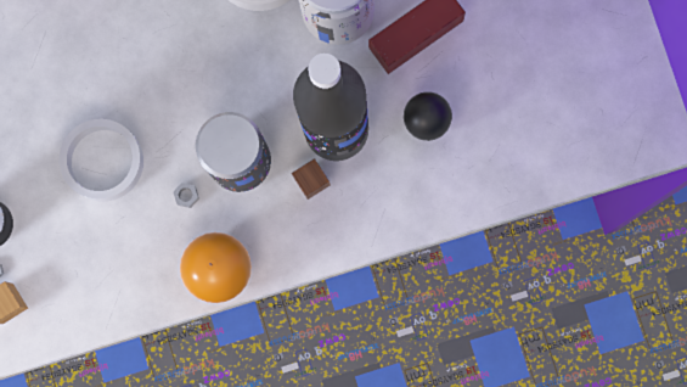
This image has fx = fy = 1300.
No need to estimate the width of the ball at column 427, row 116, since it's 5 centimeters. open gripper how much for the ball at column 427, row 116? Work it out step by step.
Real size = 5.0 cm (your figure)
Answer: 5.0 cm
